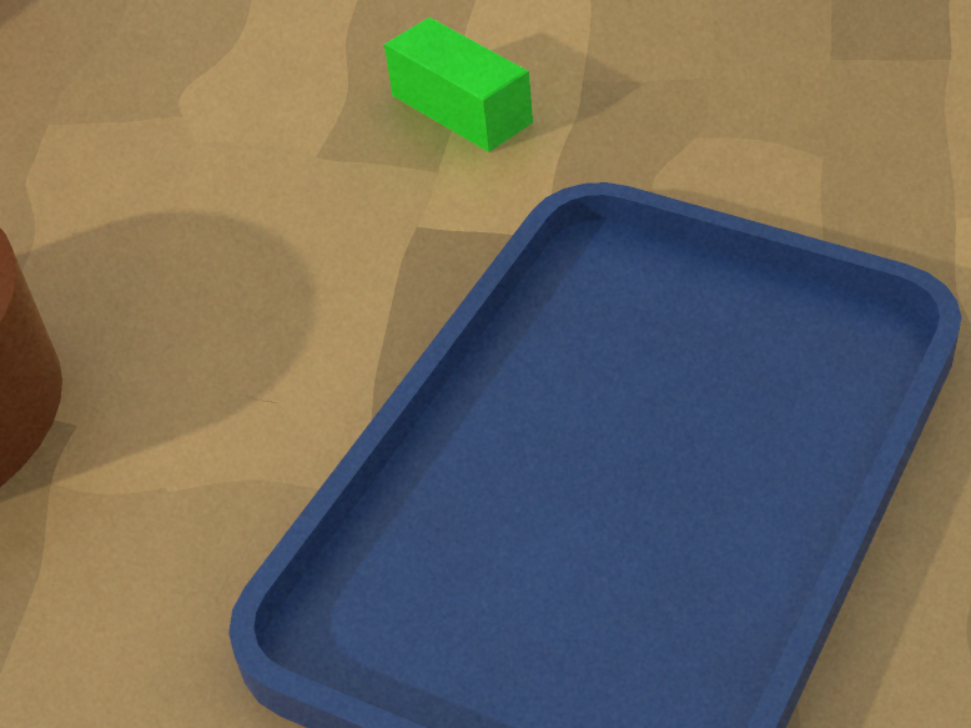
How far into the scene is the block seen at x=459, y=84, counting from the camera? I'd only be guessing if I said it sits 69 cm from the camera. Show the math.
True span ~ 6.2 cm
Opposite edges: (388, 41), (530, 124)
Span in pixels = sqrt((530 - 388)**2 + (124 - 41)**2) = 164 px
Focal length ~ 1570 px
Distance = focal length * true span / span in pixels = 1570 * 6.2 / 164 = 59.4 cm
